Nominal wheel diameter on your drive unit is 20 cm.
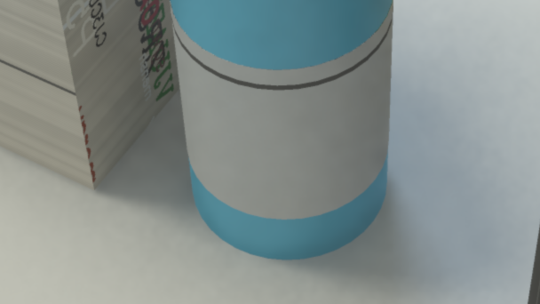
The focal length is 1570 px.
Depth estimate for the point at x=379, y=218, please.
35.3 cm

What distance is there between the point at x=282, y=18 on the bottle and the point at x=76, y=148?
8 cm

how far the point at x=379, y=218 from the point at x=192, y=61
6.8 cm

